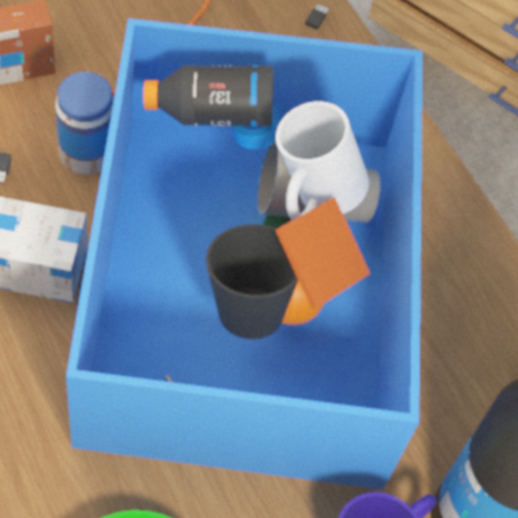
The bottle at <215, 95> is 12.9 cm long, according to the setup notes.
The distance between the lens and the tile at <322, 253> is 117.3 cm.
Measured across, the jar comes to 5.5 cm.
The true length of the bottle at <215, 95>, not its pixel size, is 12.9 cm.
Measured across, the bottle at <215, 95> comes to 5.9 cm.
